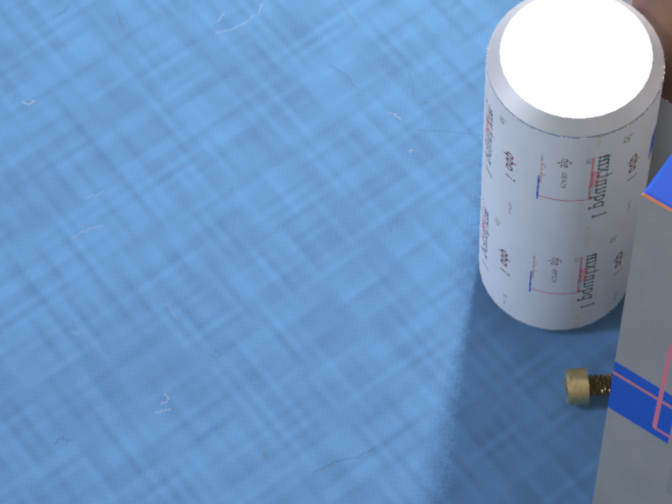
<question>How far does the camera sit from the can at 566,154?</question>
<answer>26.1 inches.</answer>
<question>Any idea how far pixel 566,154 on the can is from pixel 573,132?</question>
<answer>0.4 inches.</answer>
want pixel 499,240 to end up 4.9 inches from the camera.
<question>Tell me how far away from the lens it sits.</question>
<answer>28.7 inches.</answer>
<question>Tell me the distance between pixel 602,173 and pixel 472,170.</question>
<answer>5.1 inches.</answer>
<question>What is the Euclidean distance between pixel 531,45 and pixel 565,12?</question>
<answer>0.6 inches.</answer>
